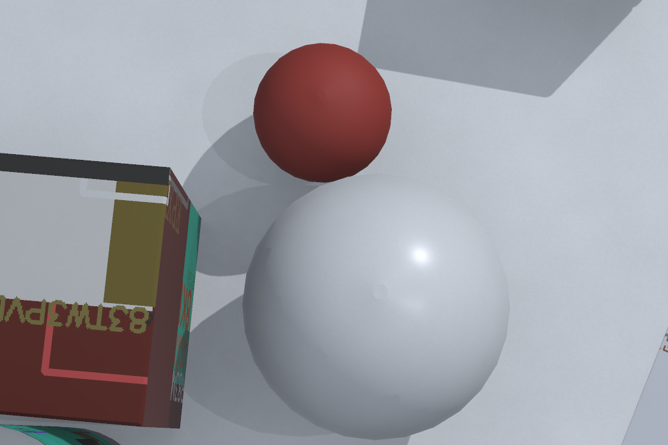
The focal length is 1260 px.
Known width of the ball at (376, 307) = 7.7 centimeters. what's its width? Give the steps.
Real size = 7.7 cm, as given
There's nothing to calculate: the width is 7.7 cm.
